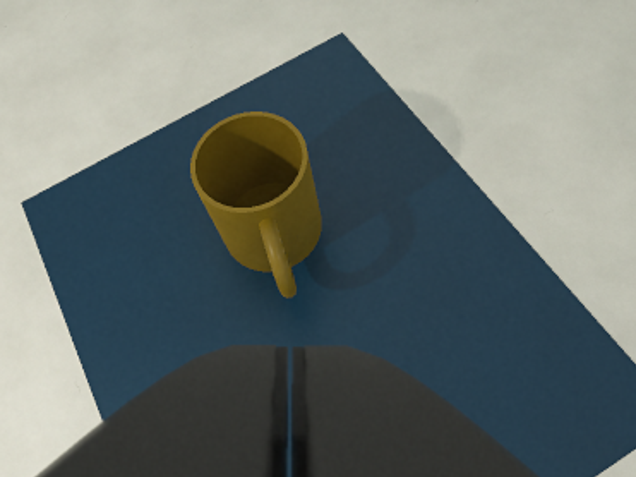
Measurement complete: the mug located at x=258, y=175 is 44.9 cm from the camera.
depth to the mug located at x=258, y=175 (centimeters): 44.9
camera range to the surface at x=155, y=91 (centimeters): 51.6
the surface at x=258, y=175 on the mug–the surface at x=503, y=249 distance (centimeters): 17.1
